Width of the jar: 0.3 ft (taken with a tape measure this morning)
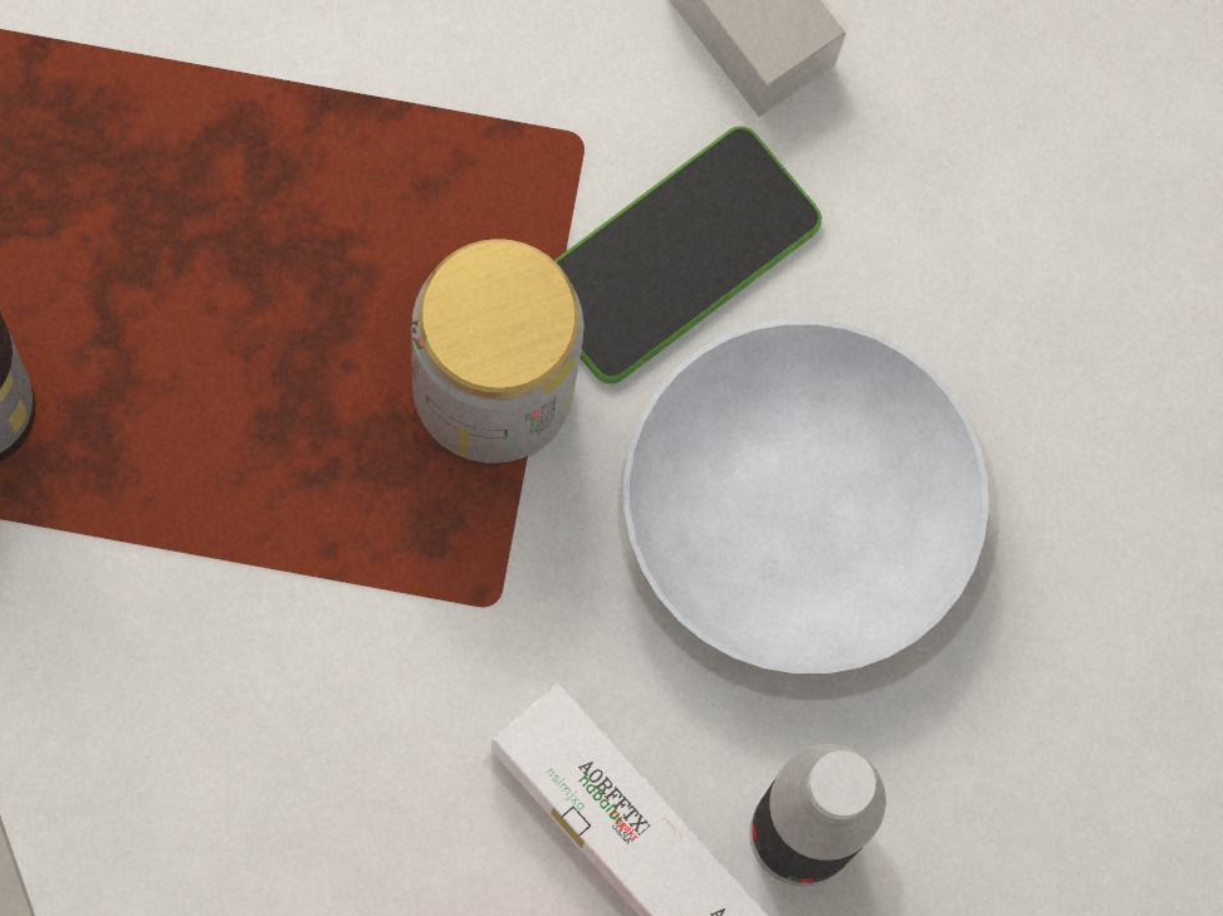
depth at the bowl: 6.4 ft.
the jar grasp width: 0.3 ft.
